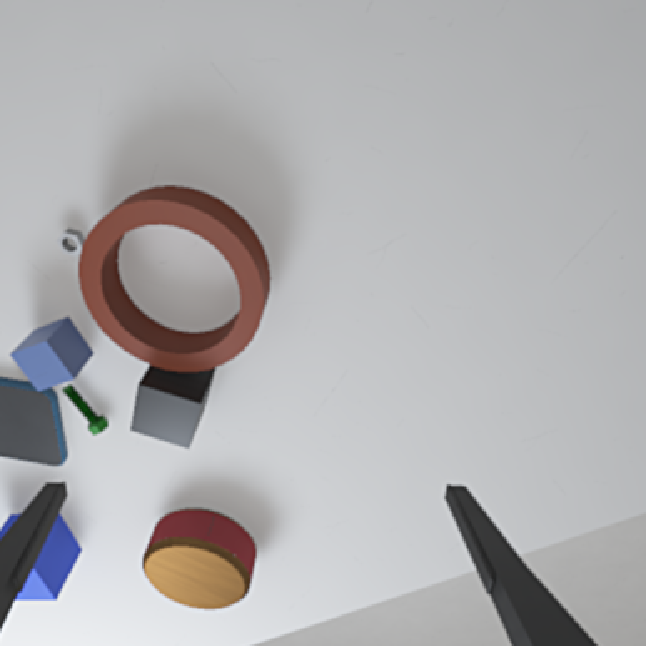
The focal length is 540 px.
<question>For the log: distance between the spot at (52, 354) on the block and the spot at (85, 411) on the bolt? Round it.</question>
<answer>around 0.06 m</answer>
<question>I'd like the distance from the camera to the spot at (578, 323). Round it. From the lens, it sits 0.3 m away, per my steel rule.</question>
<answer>0.3 m</answer>
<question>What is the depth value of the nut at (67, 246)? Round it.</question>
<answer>around 0.29 m</answer>
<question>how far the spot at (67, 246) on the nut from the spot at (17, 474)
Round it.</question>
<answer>around 0.22 m</answer>
